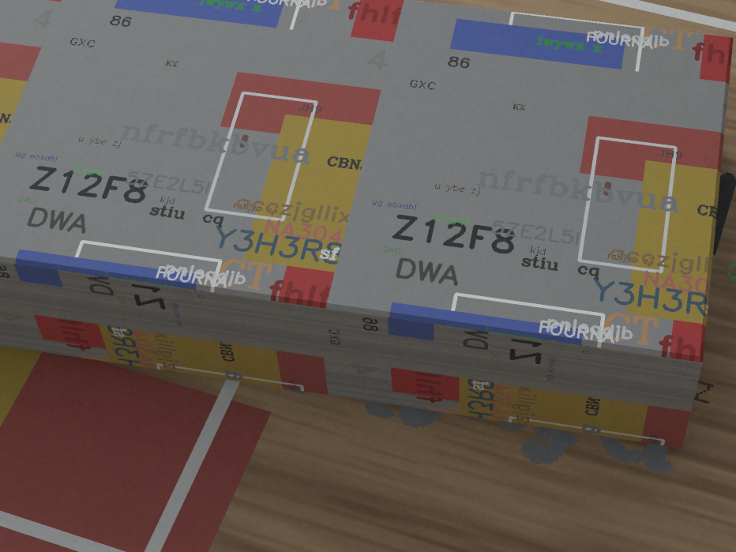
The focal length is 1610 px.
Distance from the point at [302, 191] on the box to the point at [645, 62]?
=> 0.08 m
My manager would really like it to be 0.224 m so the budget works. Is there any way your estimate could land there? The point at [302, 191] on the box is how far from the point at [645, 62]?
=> Roughly 0.08 m in a straight line.
